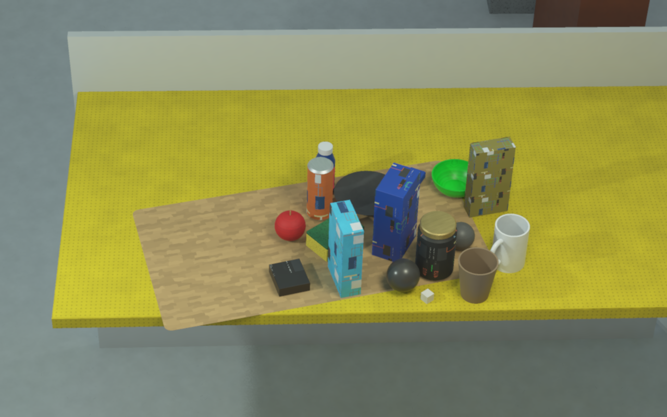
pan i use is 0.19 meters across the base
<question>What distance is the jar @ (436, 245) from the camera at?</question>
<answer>3.15 meters</answer>
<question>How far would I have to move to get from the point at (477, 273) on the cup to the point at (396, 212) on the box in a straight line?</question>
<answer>0.2 meters</answer>
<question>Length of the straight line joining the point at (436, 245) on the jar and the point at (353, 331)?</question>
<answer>1.1 meters</answer>
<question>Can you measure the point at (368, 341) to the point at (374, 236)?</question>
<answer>1.05 meters</answer>
